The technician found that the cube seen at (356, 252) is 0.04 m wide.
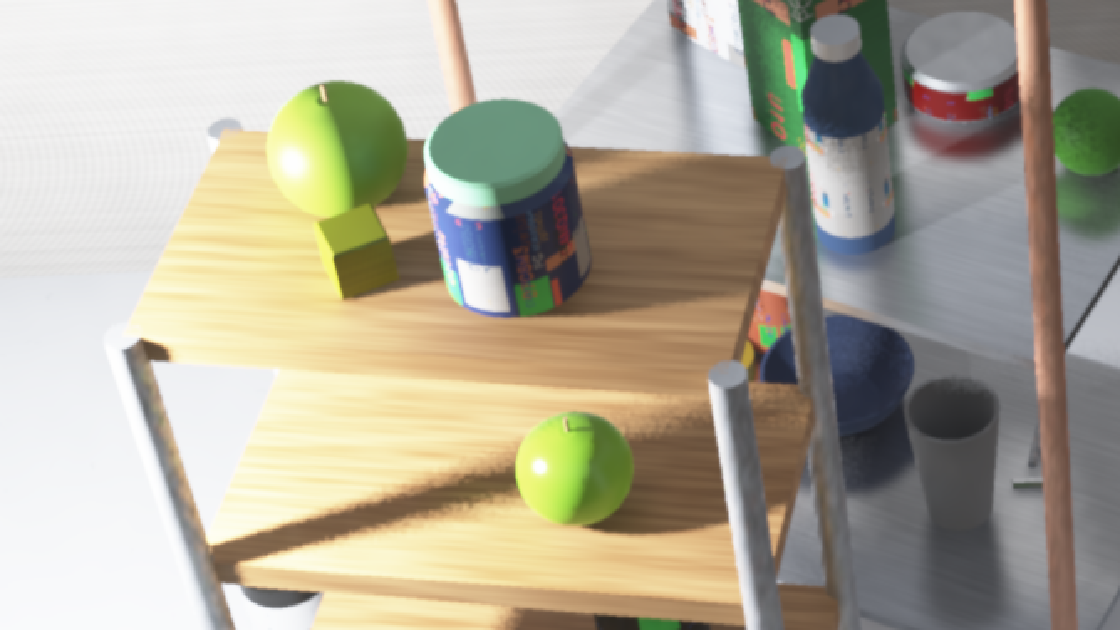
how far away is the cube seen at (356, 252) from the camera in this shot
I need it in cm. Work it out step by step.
True size ≈ 4.0 cm, as given
Endpoints: (324, 263), (390, 239)
Size in the image = √((390 − 324)² + (263 − 239)²) = 70 px
Focal length ≈ 3050 px
Distance = focal length × true size ÷ size in the image = 3050 × 4.0 ÷ 70 = 174.3 cm
